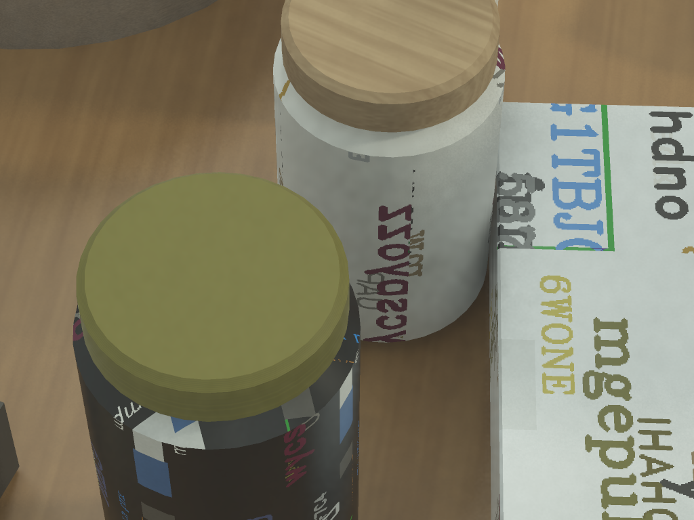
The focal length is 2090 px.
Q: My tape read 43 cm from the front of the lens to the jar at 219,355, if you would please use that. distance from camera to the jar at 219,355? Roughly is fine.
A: 43 cm
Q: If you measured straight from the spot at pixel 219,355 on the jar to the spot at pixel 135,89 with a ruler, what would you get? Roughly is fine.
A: 26 cm
